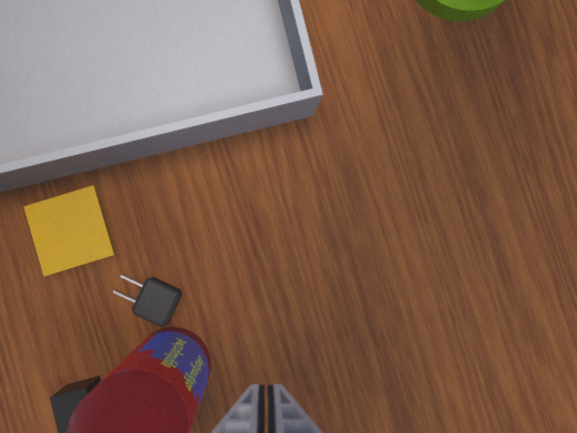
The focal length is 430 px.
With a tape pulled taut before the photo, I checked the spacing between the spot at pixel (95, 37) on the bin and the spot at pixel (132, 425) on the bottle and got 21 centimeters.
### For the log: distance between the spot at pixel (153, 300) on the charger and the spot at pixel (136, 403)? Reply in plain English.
The segment joining the spot at pixel (153, 300) on the charger and the spot at pixel (136, 403) has a length of 8.8 centimeters.

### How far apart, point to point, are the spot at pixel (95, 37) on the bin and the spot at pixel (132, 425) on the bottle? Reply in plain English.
A straight line from the spot at pixel (95, 37) on the bin to the spot at pixel (132, 425) on the bottle would be 21 centimeters long.

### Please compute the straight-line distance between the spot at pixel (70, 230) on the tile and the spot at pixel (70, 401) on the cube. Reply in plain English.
Going straight from the spot at pixel (70, 230) on the tile to the spot at pixel (70, 401) on the cube covers 9.1 centimeters.

